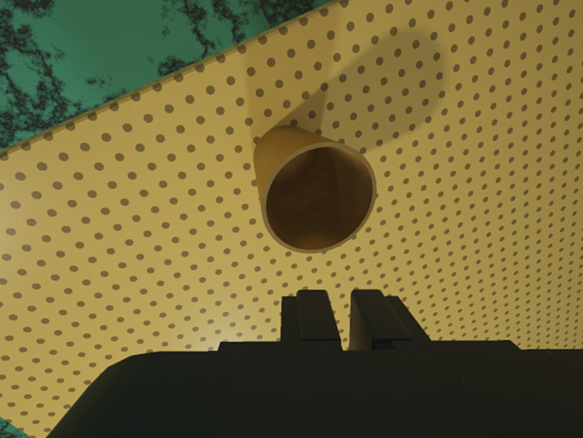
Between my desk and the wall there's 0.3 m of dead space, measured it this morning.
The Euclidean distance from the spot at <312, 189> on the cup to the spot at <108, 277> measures 0.2 m.
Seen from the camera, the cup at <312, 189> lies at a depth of 0.33 m.
